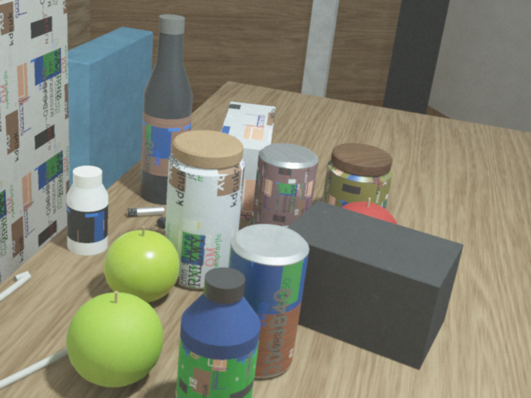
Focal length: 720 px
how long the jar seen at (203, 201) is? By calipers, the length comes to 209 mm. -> 209 mm
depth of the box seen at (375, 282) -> 837 mm
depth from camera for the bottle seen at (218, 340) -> 670 mm
